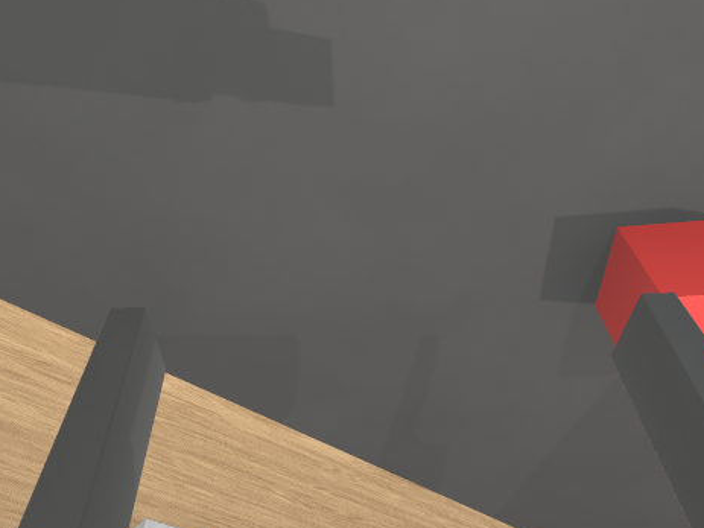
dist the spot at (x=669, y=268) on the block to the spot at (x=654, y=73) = 5 centimeters.
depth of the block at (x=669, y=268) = 17 centimeters.
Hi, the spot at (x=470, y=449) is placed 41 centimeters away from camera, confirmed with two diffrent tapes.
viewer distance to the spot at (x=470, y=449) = 41 centimeters.
